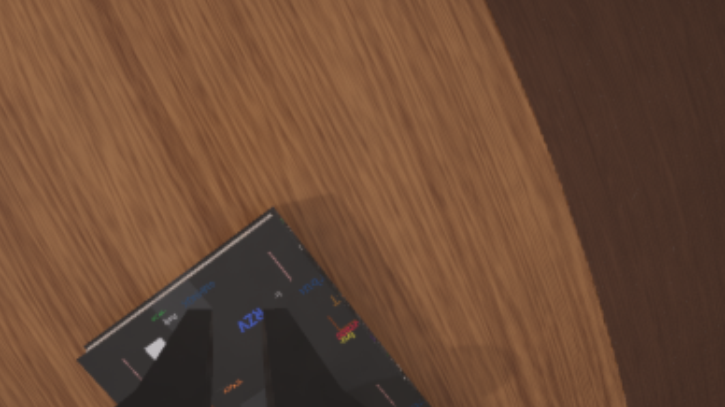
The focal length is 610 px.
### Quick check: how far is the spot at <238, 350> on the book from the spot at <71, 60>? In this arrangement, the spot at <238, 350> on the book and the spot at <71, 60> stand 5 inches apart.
Using the given value, 5 inches.

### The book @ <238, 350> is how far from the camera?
It's 8.9 inches away.

